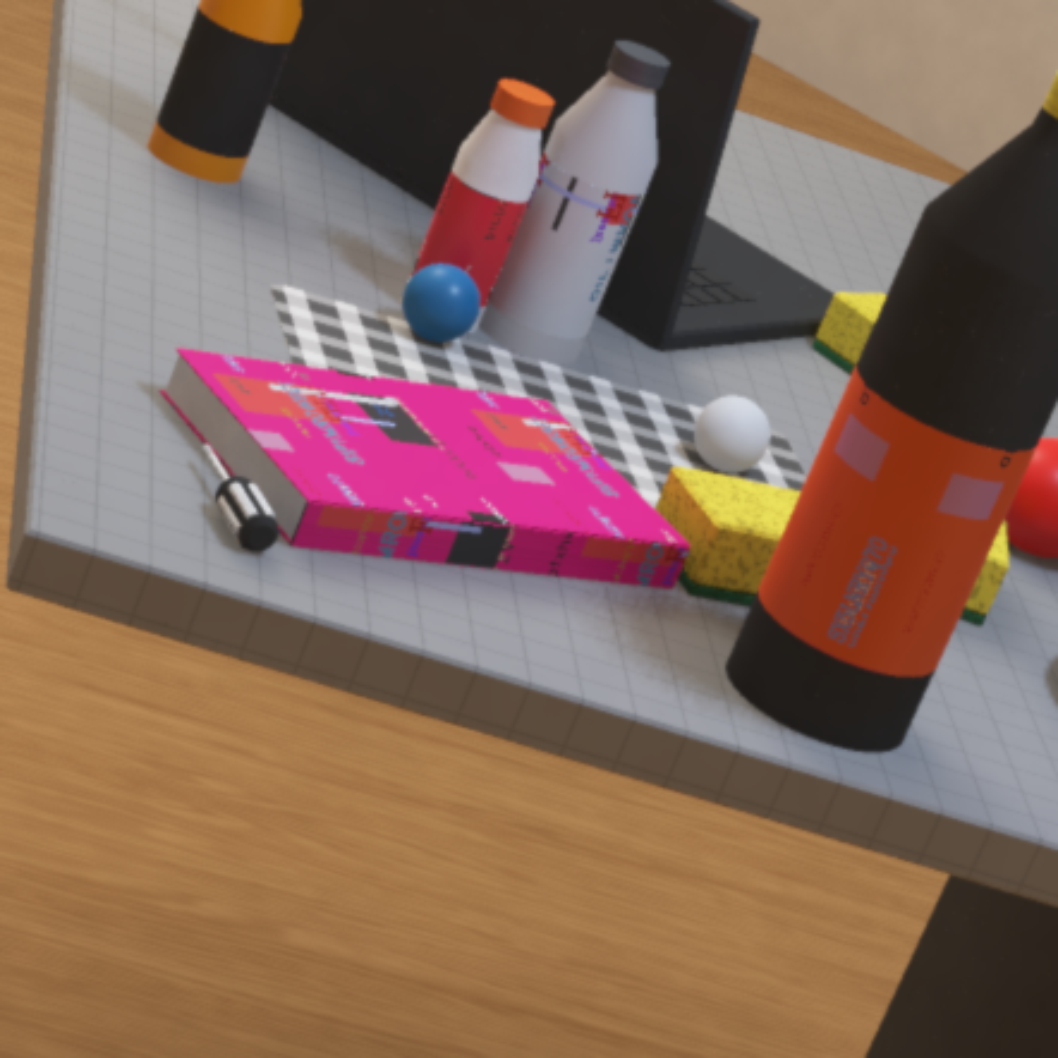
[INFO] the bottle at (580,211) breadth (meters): 0.05
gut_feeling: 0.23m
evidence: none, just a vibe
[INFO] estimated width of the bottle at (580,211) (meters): 0.05
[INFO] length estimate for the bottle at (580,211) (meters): 0.17
